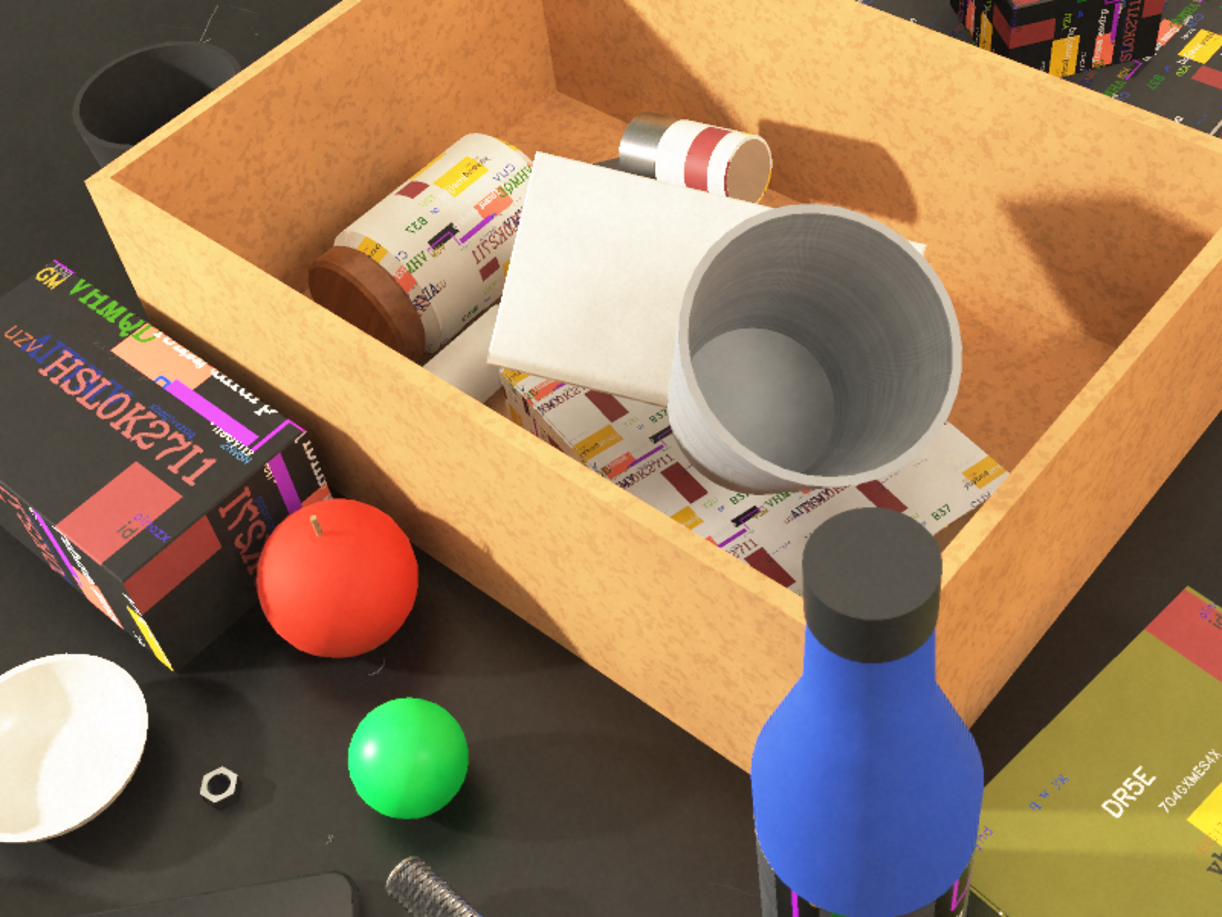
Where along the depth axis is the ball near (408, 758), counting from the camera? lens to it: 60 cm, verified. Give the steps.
Distance ≈ 60.0 cm (as stated)
There's nothing to calculate: the depth is 60.0 cm.
